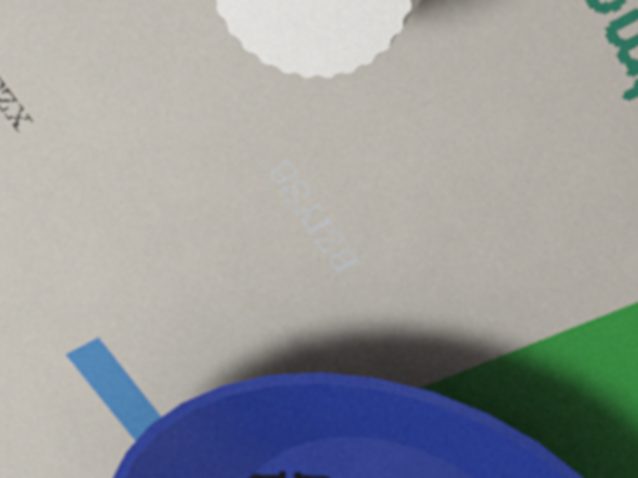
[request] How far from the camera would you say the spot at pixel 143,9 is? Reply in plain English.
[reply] In camera coordinates, the spot at pixel 143,9 has a depth of 0.231 meters.
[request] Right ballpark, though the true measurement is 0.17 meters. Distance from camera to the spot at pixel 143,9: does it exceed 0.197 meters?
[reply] nope
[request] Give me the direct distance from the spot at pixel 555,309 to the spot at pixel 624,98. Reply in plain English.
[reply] Straight-line distance, the spot at pixel 555,309 to the spot at pixel 624,98: 0.038 meters.
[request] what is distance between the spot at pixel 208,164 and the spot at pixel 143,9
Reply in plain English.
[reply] The distance from the spot at pixel 208,164 to the spot at pixel 143,9 is 0.028 meters.
